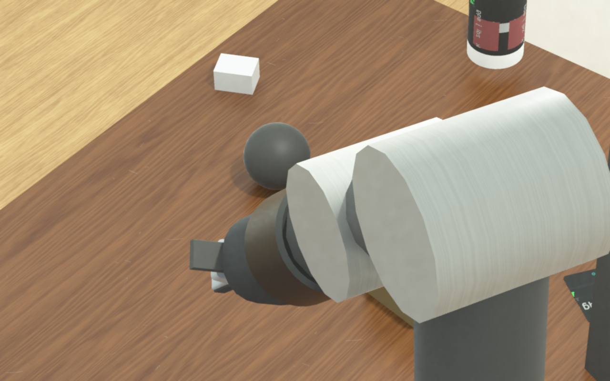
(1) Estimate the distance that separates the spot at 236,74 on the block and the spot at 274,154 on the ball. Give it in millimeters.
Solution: 147
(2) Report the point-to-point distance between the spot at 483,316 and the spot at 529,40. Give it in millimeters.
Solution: 1451
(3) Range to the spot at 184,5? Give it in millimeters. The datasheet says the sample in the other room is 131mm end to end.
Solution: 3164
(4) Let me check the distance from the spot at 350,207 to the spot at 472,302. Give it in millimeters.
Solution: 202
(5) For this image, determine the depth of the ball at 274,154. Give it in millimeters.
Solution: 1585
